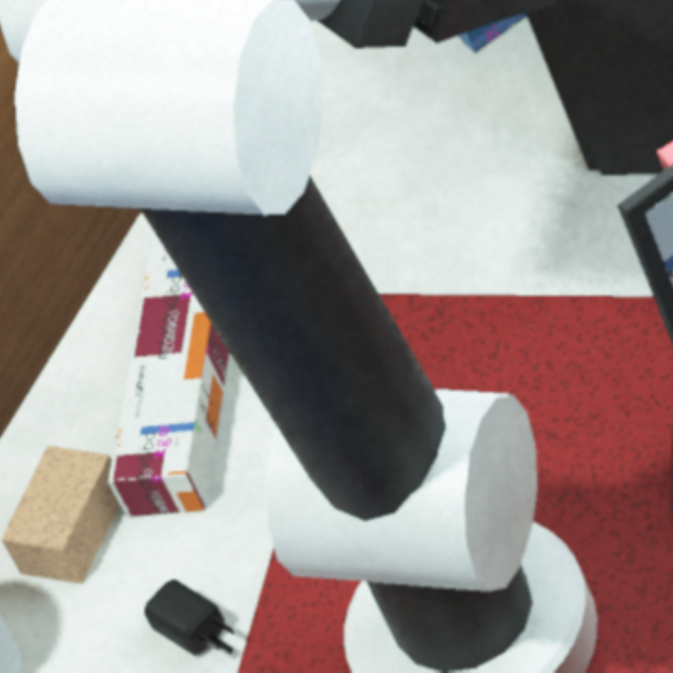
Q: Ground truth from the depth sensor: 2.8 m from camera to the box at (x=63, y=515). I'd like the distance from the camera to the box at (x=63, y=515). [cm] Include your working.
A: Depth = 280.0 cm (given)
There's nothing to calculate: the depth is 280.0 cm.
